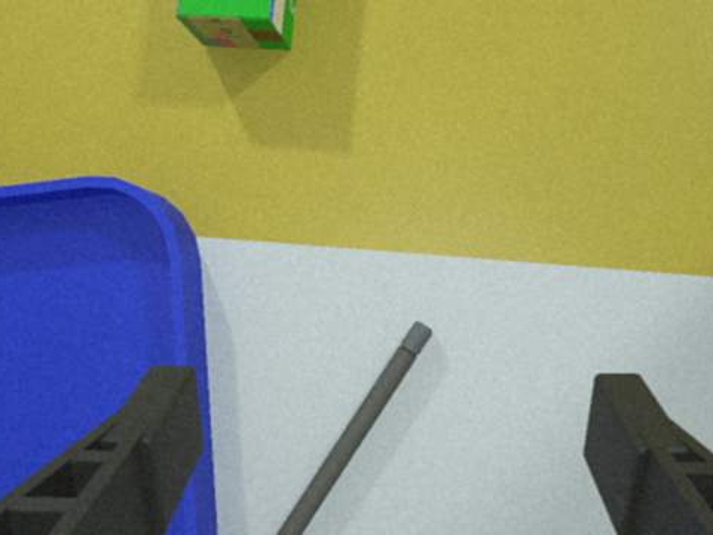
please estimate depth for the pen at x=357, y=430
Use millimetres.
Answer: 208
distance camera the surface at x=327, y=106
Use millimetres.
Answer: 227
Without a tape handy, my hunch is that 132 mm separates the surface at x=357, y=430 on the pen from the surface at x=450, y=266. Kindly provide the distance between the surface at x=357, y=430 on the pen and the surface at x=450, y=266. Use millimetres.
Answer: 63
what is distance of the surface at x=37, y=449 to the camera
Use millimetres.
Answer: 231
